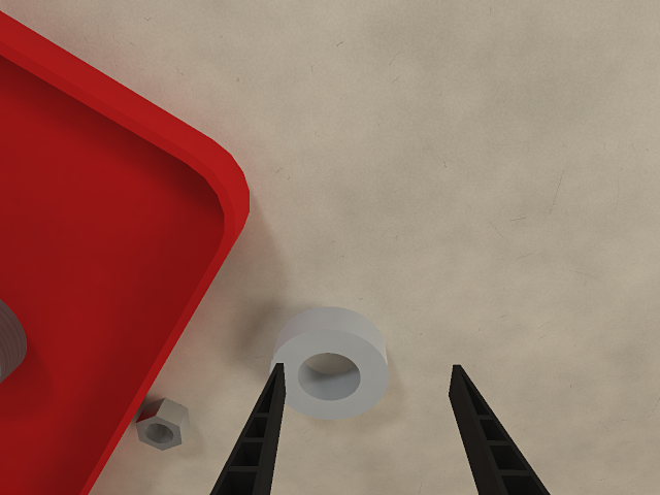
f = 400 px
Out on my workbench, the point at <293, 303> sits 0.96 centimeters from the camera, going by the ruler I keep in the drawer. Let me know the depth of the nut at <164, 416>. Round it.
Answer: 23 centimeters, roughly.
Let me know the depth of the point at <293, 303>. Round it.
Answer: It looks closer to 21 centimeters, so I'd double-check that 0.96 centimeters.
